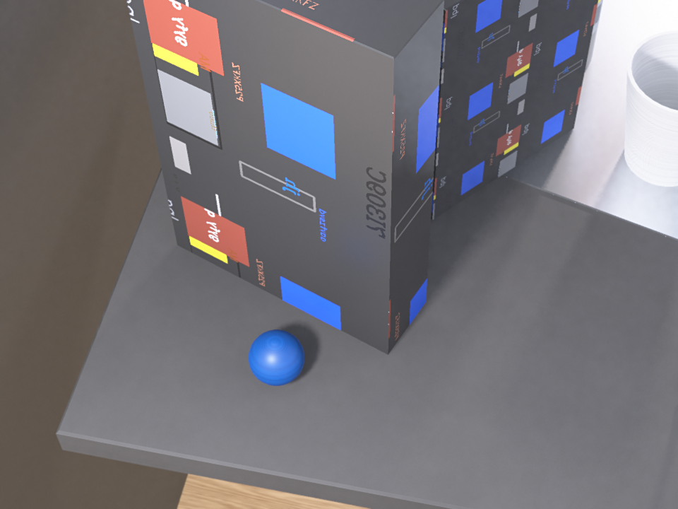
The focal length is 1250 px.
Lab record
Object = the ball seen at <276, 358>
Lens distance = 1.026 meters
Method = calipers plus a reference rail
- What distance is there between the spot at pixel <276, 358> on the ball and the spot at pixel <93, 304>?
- 0.508 meters.
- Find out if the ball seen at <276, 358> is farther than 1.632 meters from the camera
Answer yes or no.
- No.
